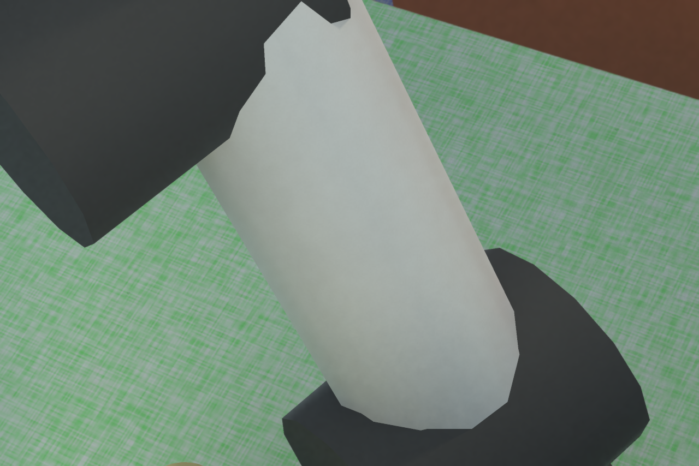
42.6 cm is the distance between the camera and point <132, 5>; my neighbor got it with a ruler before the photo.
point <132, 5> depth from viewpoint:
42.6 cm
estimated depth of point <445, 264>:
51 cm
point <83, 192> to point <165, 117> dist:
3 cm
